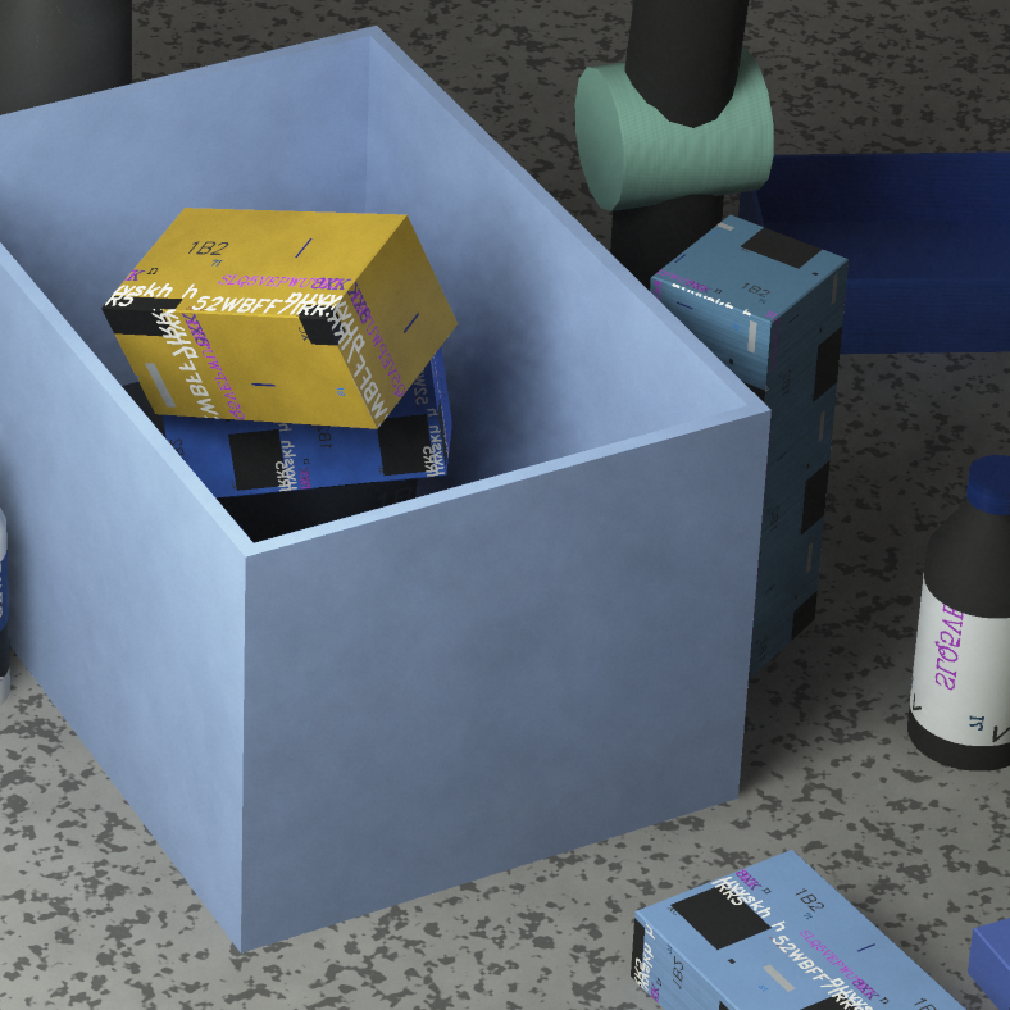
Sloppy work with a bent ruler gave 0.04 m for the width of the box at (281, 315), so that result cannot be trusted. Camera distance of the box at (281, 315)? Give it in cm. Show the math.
True size ≈ 9.9 cm
Endpoints: (275, 421), (282, 210)
Size in pixels = √((282 - 275)² + (421 - 210)²) = 211 px
Focal length ≈ 4940 px
Depth = focal length × true size / size in pixels = 4940 × 9.9 / 211 = 231.8 cm
